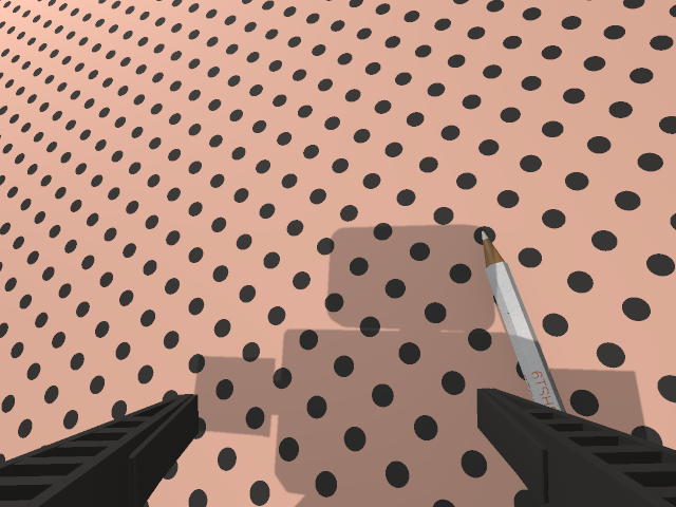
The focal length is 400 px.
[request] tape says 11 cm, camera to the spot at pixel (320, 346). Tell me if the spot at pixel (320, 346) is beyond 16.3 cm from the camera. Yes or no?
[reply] No.
